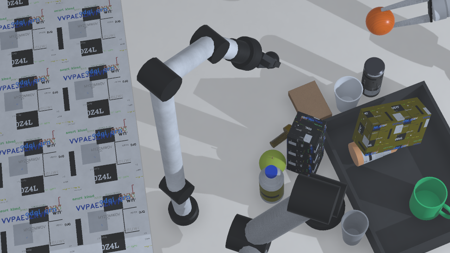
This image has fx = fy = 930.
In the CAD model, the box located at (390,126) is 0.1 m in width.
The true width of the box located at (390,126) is 0.1 m.
